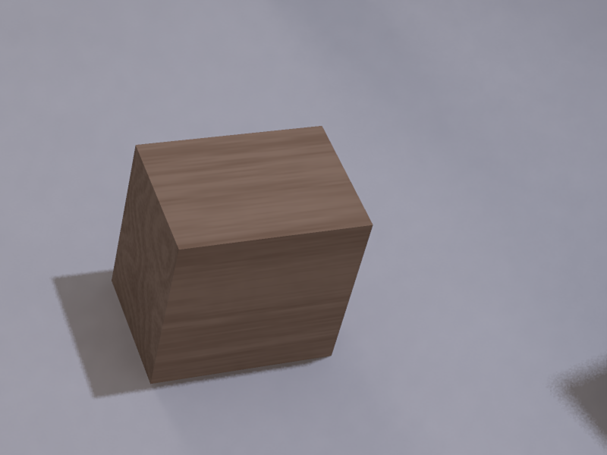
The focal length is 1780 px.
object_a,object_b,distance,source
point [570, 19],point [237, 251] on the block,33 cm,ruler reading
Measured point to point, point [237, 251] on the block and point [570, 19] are 33 cm apart.
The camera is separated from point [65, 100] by 80 cm.
